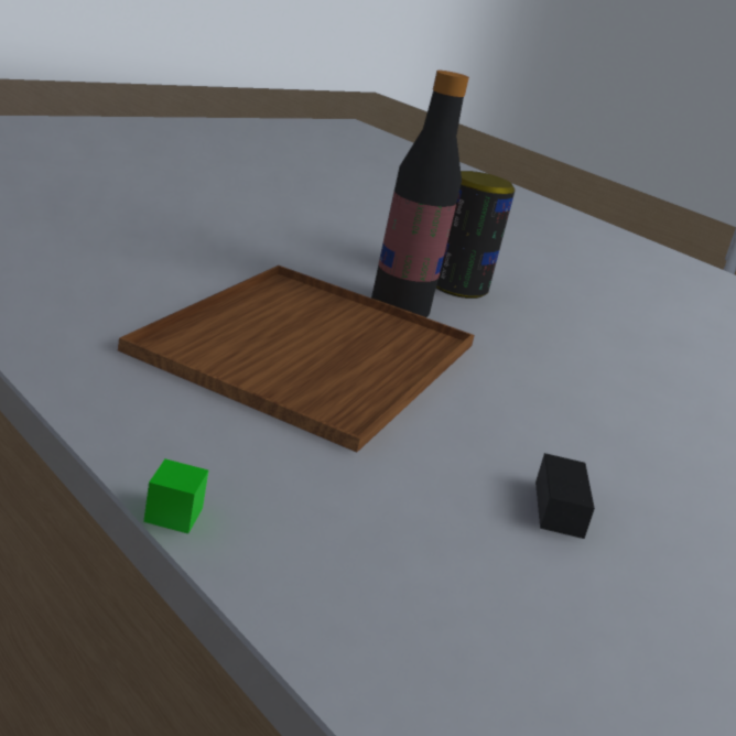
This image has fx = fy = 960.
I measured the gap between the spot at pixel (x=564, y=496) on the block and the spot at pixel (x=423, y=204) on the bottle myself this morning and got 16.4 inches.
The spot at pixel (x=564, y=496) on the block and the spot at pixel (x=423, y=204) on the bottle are 16.4 inches apart.
